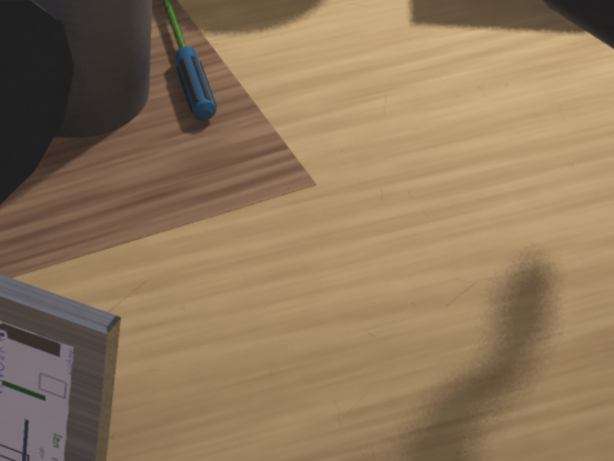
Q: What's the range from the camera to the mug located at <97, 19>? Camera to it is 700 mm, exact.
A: Along the camera's viewing axis, the mug located at <97, 19> is 700 mm out.
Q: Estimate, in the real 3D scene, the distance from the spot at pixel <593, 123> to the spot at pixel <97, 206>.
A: The direct distance between the spot at pixel <593, 123> and the spot at pixel <97, 206> works out to 192 mm.
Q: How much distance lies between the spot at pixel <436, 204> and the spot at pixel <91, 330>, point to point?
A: As the crow flies, the spot at pixel <436, 204> to the spot at pixel <91, 330> is 316 mm.
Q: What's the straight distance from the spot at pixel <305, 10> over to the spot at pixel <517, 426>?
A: The vector from the spot at pixel <305, 10> to the spot at pixel <517, 426> has a length of 223 mm.
